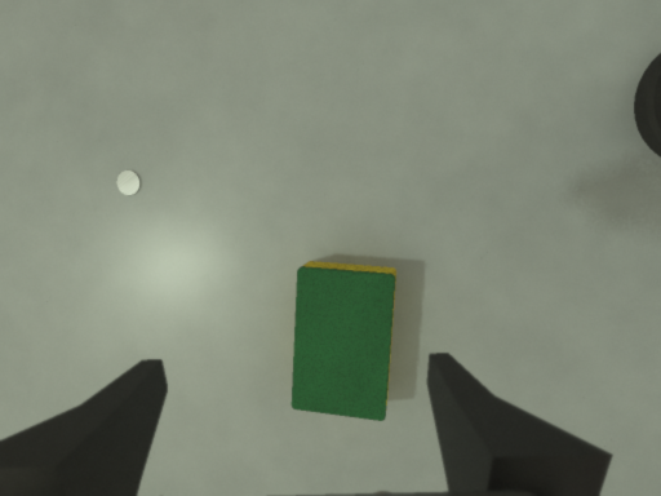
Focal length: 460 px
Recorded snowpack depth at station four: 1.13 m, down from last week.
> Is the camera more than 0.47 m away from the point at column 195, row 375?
no
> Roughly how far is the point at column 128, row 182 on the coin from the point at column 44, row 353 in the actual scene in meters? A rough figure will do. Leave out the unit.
0.18
